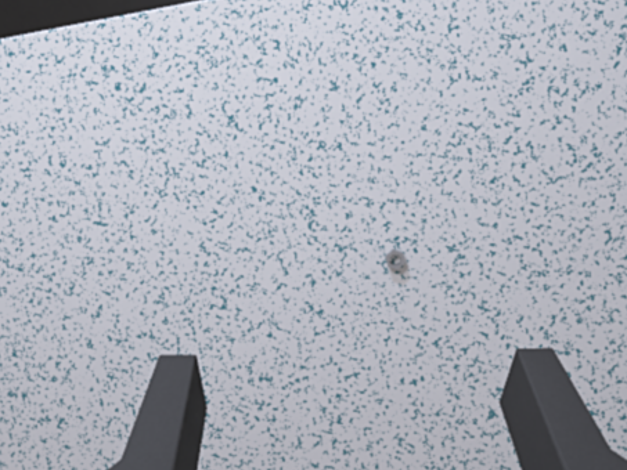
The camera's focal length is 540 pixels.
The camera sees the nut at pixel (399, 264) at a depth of 393 millimeters.
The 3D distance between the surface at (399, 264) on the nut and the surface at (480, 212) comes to 69 millimeters.
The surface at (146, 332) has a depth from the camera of 427 millimeters.
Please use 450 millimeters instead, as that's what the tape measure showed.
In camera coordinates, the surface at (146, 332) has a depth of 450 millimeters.
